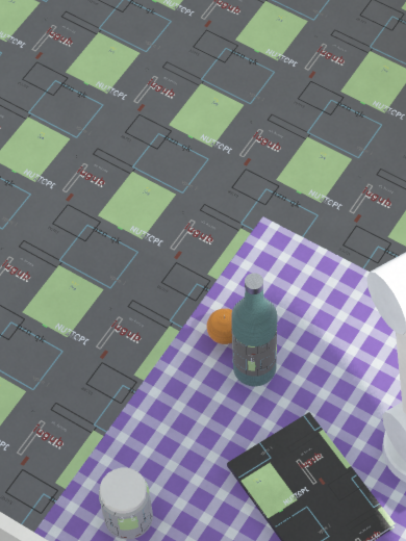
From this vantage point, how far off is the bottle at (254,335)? 258 centimeters, roughly.
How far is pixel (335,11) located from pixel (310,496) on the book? The distance is about 194 centimeters.
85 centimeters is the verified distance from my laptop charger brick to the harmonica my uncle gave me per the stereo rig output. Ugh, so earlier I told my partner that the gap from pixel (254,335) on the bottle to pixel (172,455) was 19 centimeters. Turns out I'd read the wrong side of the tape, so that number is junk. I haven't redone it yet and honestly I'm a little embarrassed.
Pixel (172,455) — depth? I'd say 268 centimeters.
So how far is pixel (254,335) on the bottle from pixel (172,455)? That's roughly 27 centimeters.
